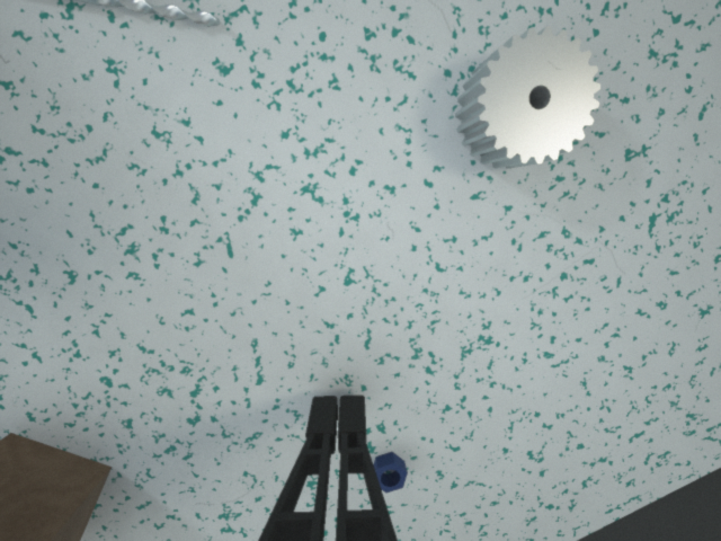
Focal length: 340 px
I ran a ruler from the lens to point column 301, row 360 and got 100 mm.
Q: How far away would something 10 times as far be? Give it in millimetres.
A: 1000 mm
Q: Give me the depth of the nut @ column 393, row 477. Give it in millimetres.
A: about 108 mm
